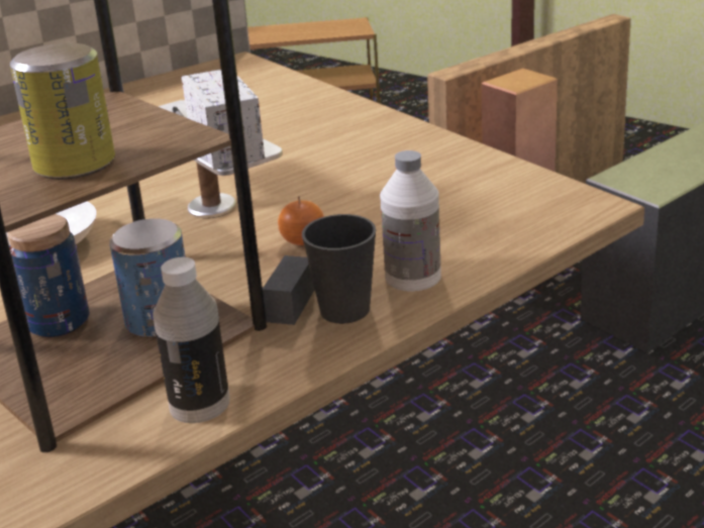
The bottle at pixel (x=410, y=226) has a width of 2.5 inches.
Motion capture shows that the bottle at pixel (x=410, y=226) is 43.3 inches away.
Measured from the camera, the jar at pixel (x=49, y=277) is 40.2 inches away.
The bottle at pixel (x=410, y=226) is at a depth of 43.3 inches.
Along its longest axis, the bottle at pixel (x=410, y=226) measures 6.8 inches.
